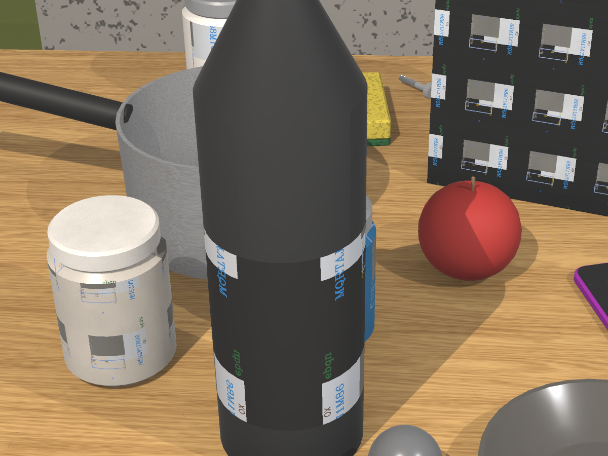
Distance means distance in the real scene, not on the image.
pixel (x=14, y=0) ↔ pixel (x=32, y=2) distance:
5.4 centimetres
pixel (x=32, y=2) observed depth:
303.2 centimetres
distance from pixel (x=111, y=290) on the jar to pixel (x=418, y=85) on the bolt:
47.8 centimetres
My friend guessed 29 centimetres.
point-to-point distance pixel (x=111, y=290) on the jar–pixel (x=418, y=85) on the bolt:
47.8 centimetres
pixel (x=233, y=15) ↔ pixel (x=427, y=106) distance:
53.2 centimetres
